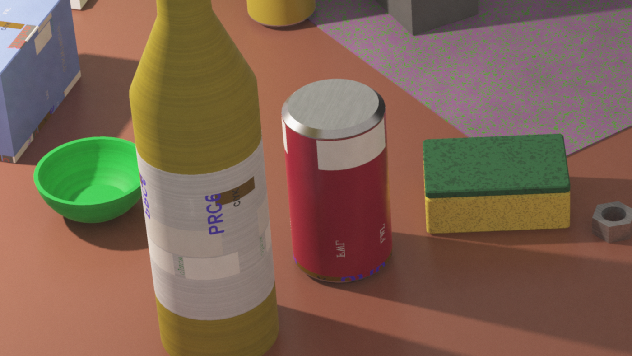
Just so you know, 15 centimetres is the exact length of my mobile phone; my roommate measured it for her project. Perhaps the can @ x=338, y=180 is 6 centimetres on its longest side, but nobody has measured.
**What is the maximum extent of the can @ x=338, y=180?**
The overall length of the can @ x=338, y=180 works out to 13 centimetres.

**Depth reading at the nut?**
The scene depth at the nut is 146 centimetres.

